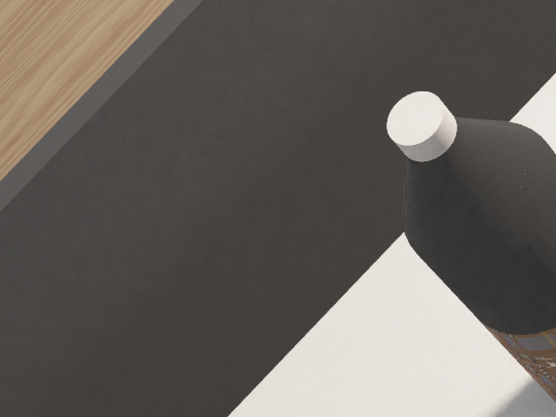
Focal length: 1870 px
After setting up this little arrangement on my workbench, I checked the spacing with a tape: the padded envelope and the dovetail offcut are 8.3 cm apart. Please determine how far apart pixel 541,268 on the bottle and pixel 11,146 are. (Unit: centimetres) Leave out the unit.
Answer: 167.5
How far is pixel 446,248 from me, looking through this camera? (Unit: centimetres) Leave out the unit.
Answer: 93.4
